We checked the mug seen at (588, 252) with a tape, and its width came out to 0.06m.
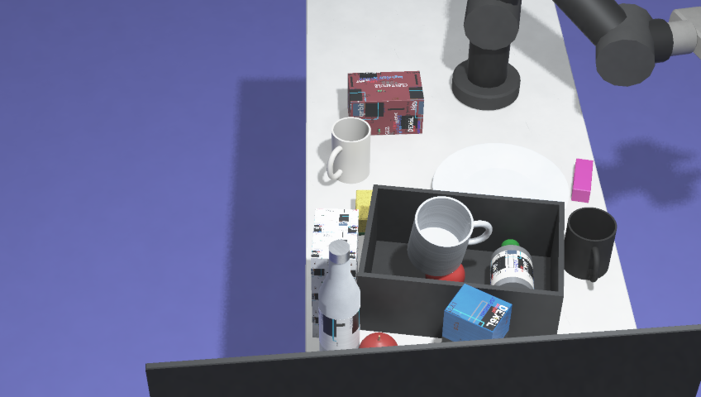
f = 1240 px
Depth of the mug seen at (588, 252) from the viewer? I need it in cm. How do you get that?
Real span ≈ 6.0 cm (given)
Endpoints: (564, 238), (612, 249)
Apparent span = √((612 − 564)² + (249 − 238)²) = 49 px
Depth = focal length × real span / apparent span = 1240 × 6.0 / 49 = 151.8 cm
